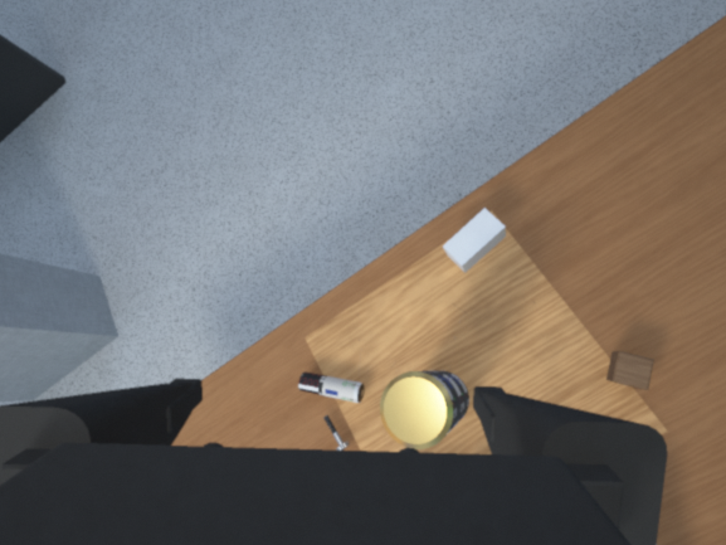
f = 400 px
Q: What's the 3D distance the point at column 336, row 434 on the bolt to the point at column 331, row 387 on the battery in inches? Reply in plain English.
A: My estimate is 2 inches.
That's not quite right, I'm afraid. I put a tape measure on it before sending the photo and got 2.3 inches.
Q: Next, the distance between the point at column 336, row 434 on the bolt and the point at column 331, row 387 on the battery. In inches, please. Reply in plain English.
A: It's 2.3 inches.
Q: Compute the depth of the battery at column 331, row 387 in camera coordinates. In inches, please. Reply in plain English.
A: The camera is 19.2 inches from the battery at column 331, row 387.
